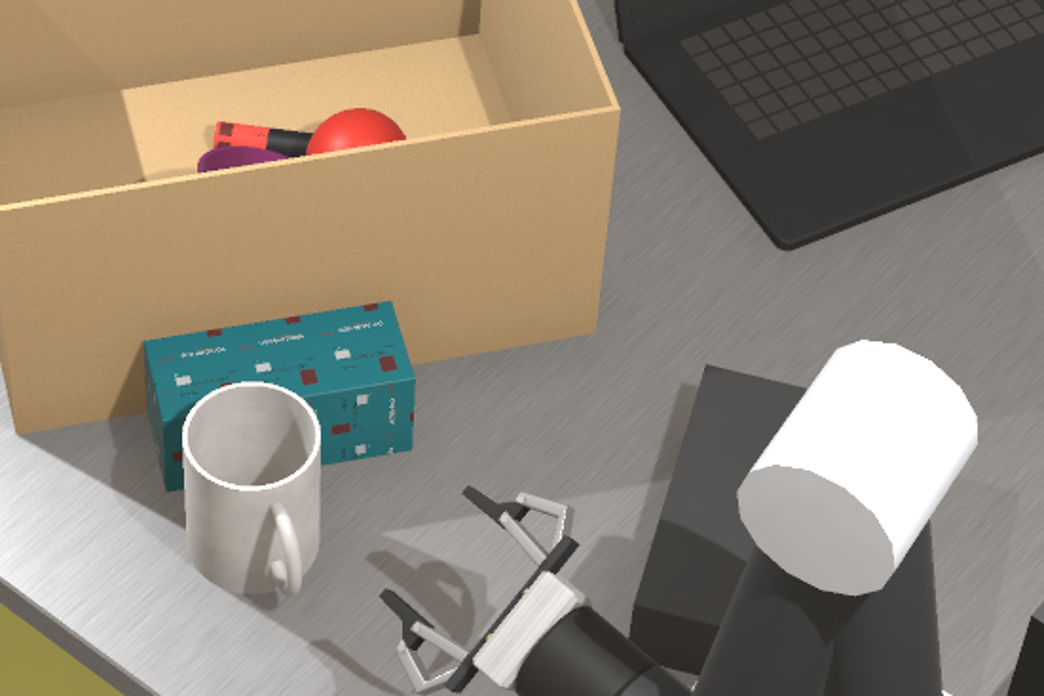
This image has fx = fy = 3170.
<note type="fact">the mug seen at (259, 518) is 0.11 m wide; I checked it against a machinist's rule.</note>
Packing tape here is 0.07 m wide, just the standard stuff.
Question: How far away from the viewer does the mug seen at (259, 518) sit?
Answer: ~2.58 m

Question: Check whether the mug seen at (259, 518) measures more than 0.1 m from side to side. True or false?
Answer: true

